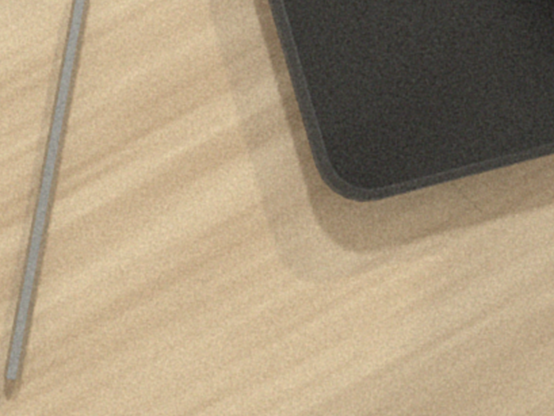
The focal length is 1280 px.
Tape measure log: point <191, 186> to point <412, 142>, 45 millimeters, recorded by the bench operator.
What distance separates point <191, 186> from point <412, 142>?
Straight line: 45 millimeters.
